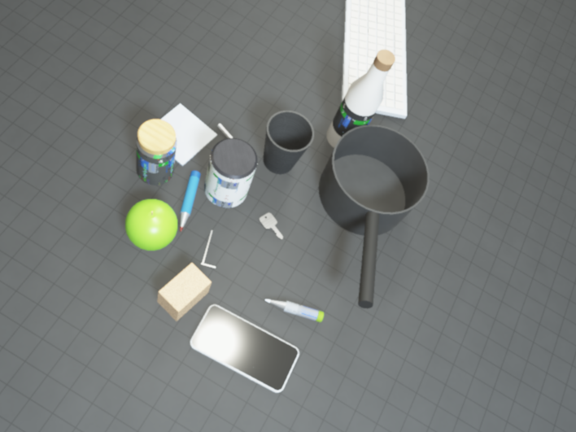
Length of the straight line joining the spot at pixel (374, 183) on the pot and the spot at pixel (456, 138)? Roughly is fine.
Around 22 cm
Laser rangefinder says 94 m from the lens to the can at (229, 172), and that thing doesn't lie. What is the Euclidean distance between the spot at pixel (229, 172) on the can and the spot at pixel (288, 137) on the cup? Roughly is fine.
Around 18 cm
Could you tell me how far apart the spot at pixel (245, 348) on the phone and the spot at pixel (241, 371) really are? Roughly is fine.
Around 3 cm
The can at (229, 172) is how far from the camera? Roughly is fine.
I think there's been a mix-up: it looks like 94 cm, not 94 m.
